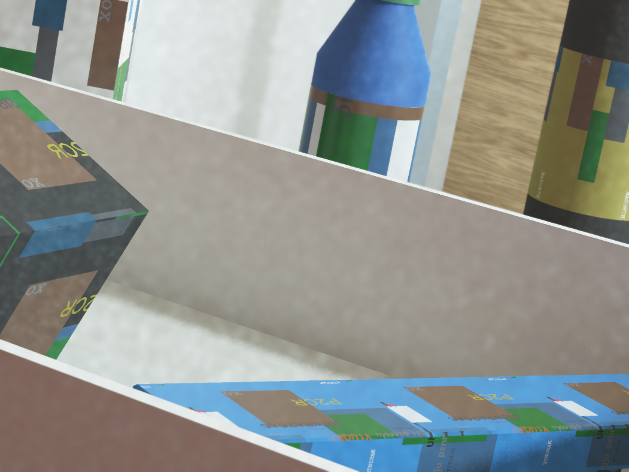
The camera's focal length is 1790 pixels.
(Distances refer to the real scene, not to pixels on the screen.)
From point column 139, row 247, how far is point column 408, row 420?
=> 25cm
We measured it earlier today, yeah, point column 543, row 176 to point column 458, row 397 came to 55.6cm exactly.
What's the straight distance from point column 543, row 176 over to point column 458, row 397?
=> 55.6cm
